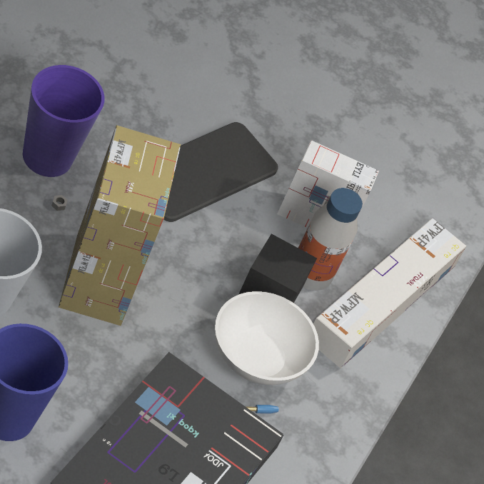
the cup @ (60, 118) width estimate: 0.06 meters.
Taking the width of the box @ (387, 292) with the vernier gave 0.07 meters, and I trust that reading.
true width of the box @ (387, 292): 0.07 meters.
